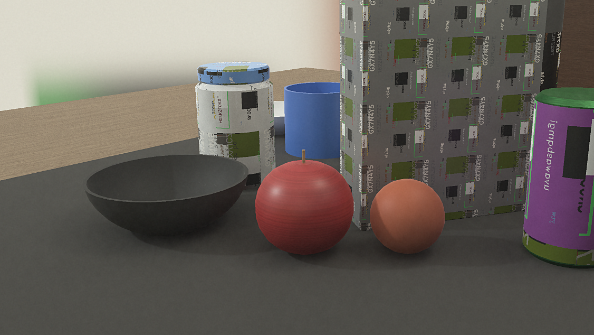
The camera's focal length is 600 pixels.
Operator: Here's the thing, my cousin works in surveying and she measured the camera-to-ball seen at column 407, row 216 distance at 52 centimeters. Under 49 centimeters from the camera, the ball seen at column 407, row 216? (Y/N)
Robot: N.
